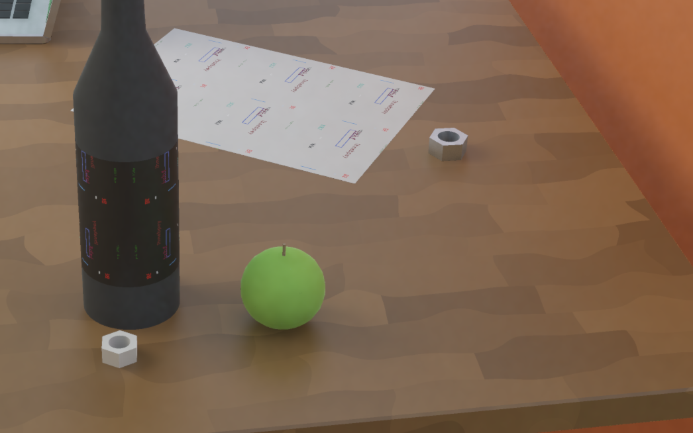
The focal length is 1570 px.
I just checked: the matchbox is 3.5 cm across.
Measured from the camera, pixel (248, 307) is 120 cm away.
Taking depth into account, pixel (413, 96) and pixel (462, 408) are 49 cm apart.
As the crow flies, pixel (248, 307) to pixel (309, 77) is 44 cm.
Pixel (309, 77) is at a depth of 159 cm.
